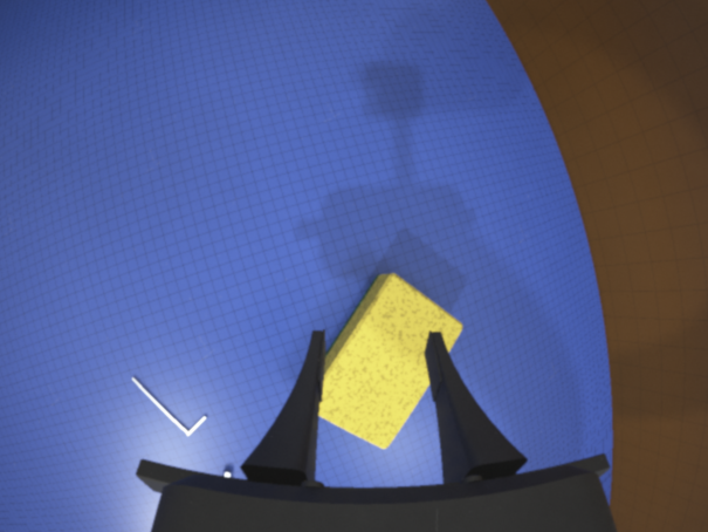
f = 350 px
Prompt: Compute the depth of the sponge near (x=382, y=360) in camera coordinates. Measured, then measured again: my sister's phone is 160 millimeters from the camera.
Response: 235 millimeters from the camera.

